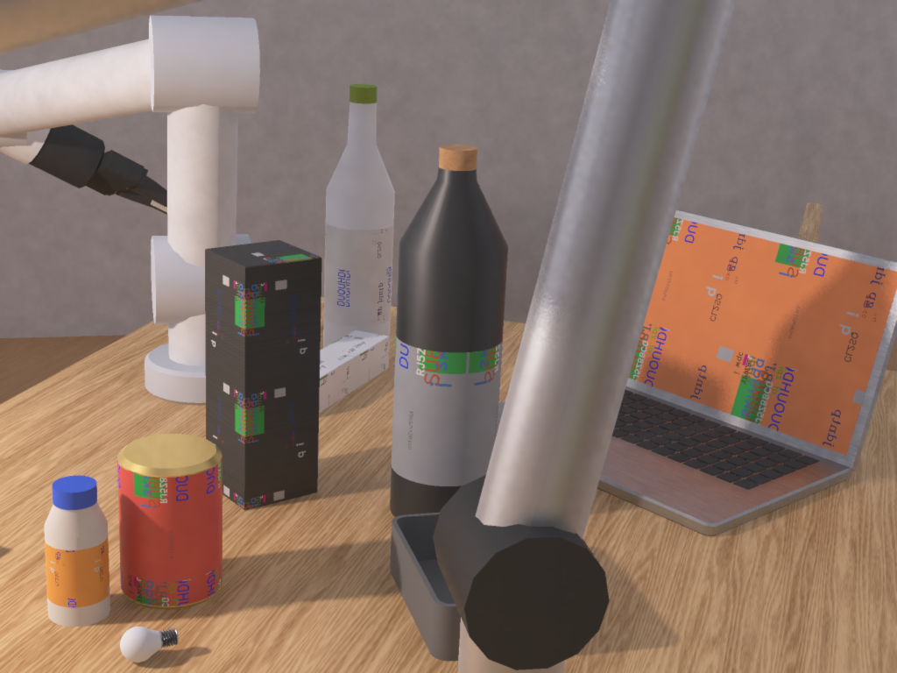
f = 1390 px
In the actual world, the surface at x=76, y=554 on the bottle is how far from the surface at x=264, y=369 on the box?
245 mm
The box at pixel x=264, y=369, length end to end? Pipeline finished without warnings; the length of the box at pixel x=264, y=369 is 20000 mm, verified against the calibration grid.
That 20000 mm doesn't fit this picture. I'd estimate 222 mm.
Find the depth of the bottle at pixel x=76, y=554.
957 mm
